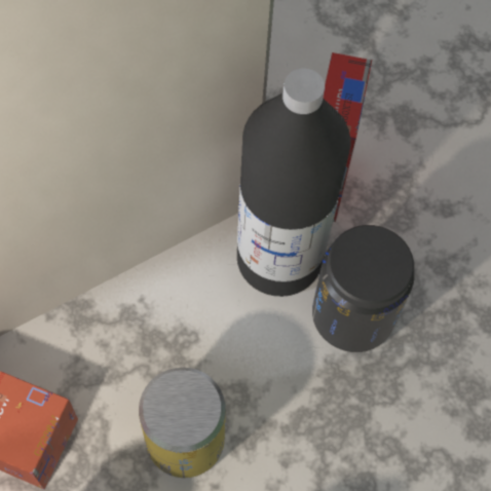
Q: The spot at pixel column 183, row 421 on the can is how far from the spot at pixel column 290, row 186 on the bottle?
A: 0.218 m
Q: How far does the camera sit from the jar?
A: 0.883 m
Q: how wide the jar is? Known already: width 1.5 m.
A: 1.5 m can't be right. It looks like about 0.079 m.
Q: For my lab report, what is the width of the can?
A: 0.07 m
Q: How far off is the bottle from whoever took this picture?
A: 0.807 m
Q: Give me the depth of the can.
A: 0.854 m
